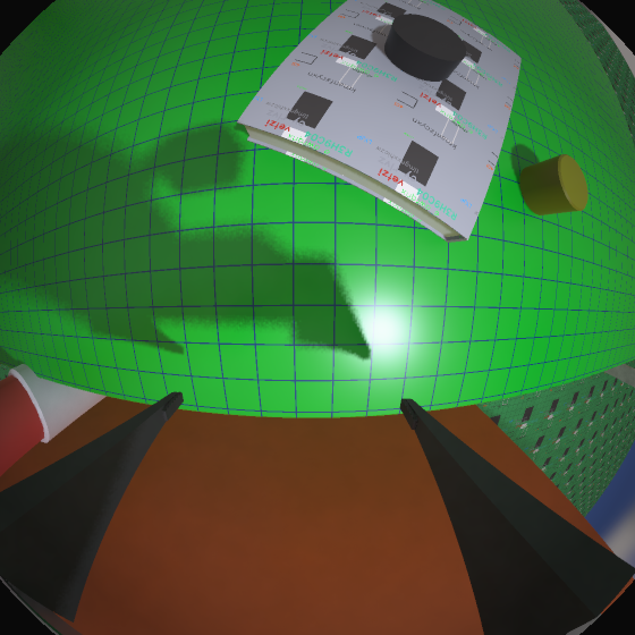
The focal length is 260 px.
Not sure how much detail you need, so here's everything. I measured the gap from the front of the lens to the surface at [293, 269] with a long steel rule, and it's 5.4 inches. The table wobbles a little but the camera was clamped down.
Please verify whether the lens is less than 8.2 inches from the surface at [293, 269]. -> yes
